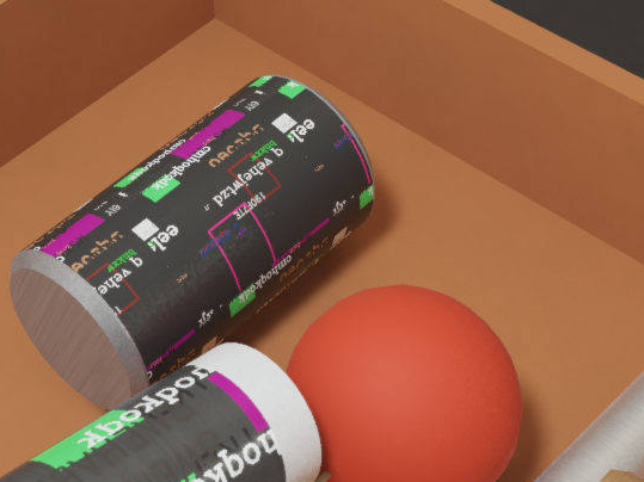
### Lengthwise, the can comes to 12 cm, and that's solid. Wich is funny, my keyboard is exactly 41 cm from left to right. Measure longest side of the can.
12 cm.

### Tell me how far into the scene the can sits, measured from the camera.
The camera is 46 cm from the can.

